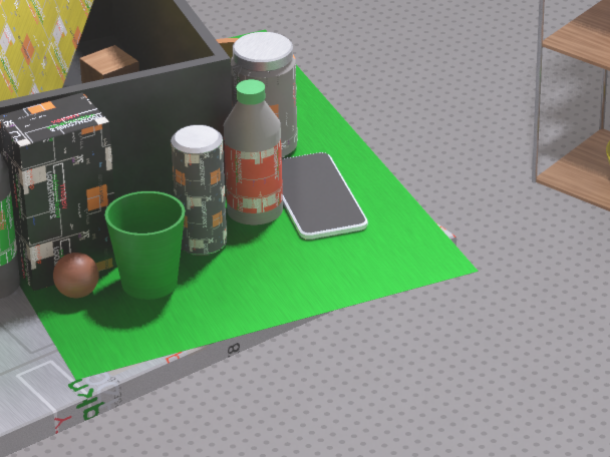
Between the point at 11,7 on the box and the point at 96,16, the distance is 0.35 meters.
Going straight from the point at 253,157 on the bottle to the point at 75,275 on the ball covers 0.23 meters.
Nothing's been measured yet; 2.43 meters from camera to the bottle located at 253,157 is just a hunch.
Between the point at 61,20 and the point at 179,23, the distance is 0.14 meters.
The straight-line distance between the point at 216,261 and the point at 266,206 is 0.09 meters.
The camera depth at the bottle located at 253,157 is 2.54 meters.
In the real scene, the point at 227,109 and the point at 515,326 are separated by 1.54 meters, point to point.
